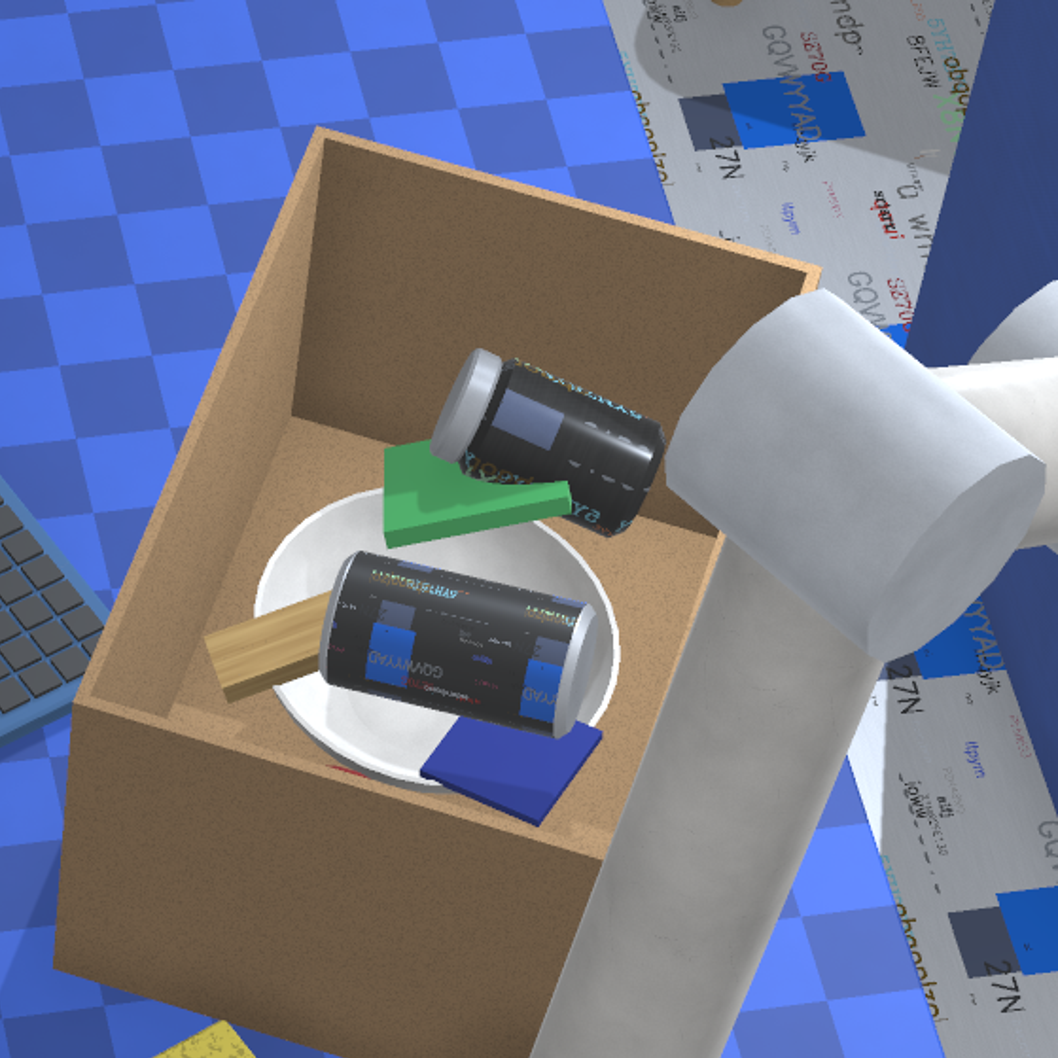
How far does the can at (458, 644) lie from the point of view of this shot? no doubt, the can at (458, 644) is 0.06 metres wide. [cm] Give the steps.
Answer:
Physical size = 6.0 cm (your figure)
Edge pixels: (442, 710), (473, 577)
Size in pixels = √((473 − 442)² + (710 − 577)²) = 137 px
Focal length ≈ 5470 px
Distance = focal length × physical size / size in pixels = 5470 × 6.0 / 137 = 239.6 cm
